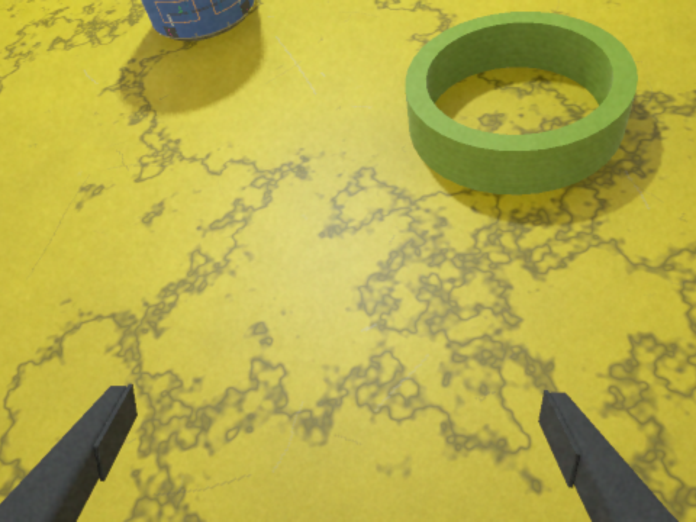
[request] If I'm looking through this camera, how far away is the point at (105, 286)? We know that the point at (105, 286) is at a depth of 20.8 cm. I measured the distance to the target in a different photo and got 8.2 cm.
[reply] 20.8 cm
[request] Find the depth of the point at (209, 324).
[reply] 19.1 cm
